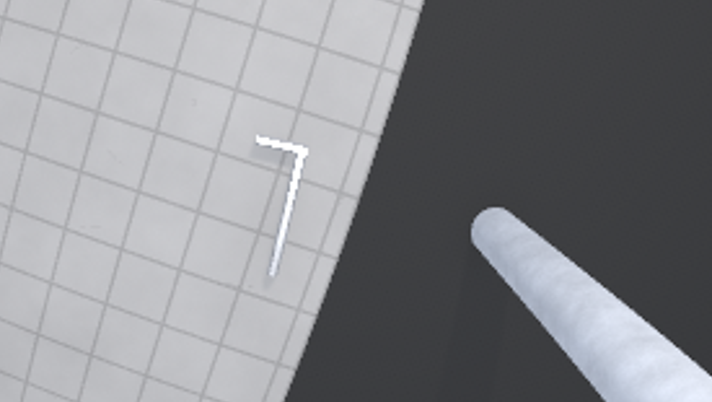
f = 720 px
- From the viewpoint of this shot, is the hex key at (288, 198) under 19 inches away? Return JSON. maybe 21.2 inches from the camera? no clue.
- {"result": true}
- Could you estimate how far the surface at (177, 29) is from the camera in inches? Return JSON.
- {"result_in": 15.4}
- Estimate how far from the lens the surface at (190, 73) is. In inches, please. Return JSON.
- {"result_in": 15.6}
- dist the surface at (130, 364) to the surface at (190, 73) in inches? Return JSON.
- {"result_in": 7.2}
